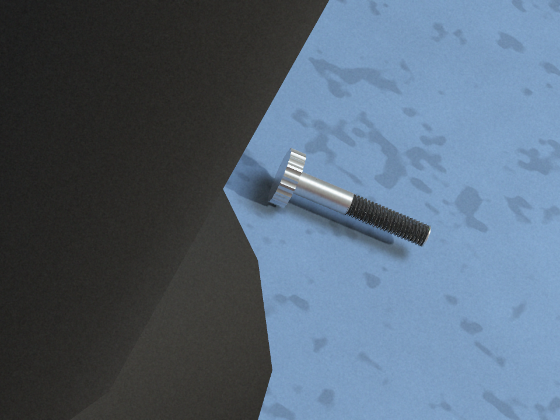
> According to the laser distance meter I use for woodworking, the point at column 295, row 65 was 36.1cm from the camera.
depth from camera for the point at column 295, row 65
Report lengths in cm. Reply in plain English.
In camera coordinates, the point at column 295, row 65 has a depth of 36.1cm.
